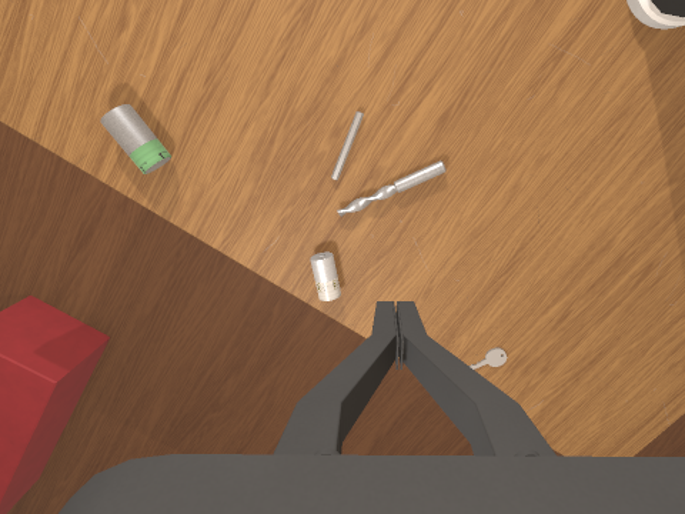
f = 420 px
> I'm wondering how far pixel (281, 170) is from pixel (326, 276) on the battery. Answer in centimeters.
12.4cm
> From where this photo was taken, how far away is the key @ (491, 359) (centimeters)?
50.4cm
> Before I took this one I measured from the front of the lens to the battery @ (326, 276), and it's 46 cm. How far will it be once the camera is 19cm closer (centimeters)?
27cm
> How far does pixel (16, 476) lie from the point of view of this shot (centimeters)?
128.6cm
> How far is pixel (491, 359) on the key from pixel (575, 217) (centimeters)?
19.4cm
